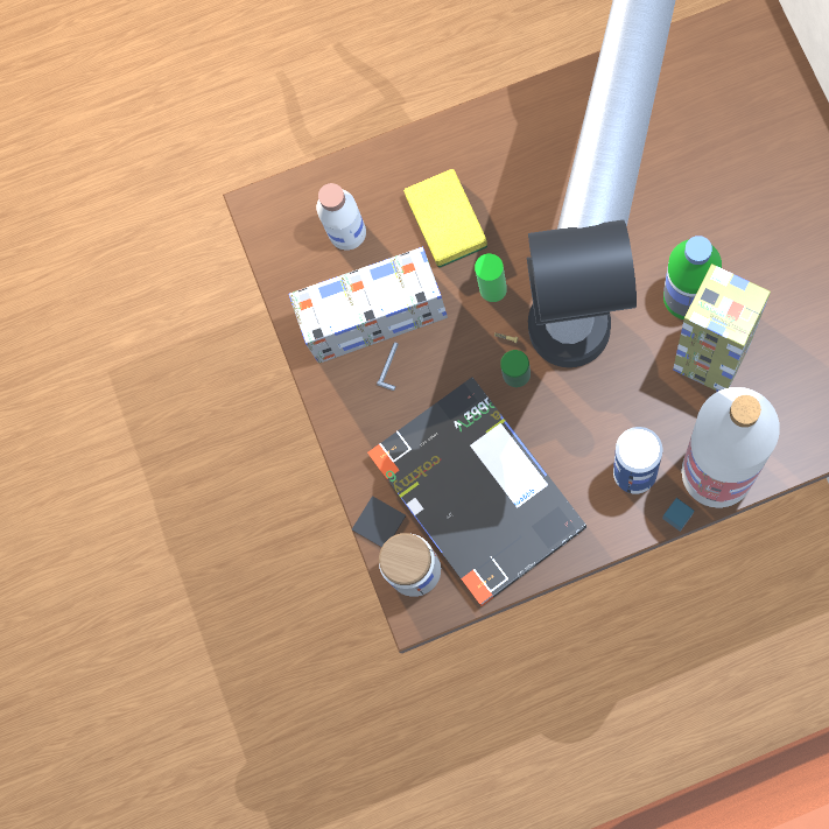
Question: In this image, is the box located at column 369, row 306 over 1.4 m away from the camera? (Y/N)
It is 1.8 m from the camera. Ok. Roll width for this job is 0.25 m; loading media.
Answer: Y.

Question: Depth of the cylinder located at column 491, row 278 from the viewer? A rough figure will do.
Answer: 1.8 m.

